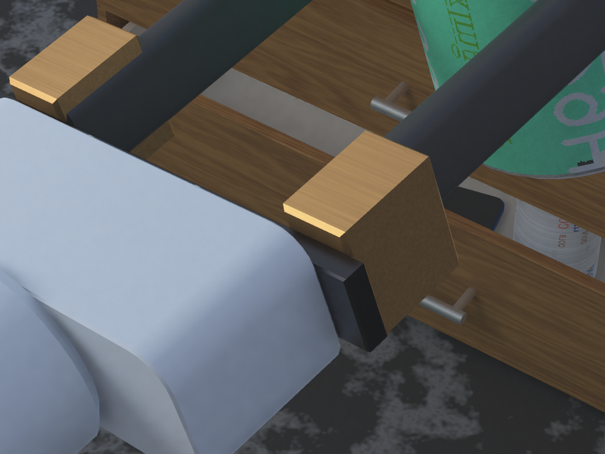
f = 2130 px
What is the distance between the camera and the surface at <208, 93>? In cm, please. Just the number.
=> 200.7
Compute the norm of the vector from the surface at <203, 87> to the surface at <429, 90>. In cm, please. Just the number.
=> 119.9
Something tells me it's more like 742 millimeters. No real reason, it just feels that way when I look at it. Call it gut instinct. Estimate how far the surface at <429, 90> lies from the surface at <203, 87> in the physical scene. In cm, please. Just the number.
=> 119.9
